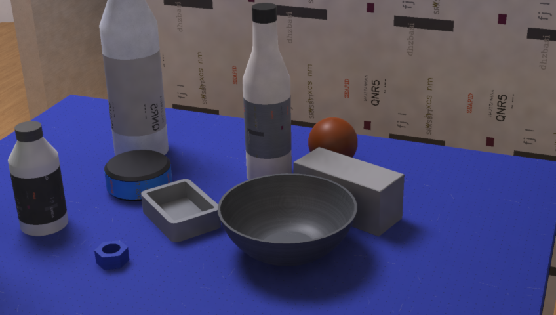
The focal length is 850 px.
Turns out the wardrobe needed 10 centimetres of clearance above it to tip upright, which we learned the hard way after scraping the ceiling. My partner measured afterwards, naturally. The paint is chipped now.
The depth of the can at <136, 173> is 107 centimetres.
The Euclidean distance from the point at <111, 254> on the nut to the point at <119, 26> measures 32 centimetres.
